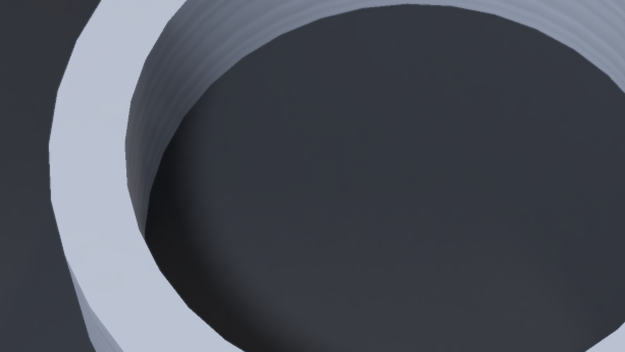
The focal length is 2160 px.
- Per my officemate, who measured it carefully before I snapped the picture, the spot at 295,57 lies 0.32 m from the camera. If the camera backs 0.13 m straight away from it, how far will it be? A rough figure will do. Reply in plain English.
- That would be 0.45 m.
